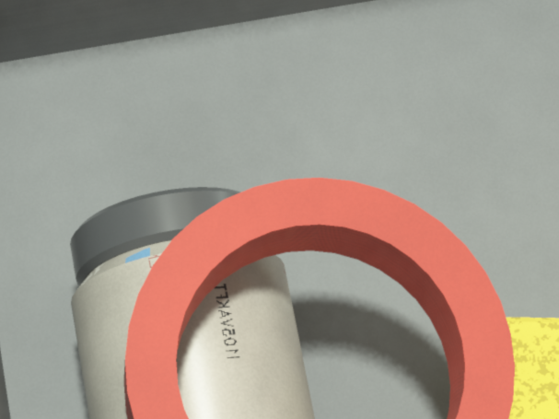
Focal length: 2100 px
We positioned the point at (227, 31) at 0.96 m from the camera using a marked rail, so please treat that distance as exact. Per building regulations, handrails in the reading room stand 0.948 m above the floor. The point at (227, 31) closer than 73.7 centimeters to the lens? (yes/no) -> no
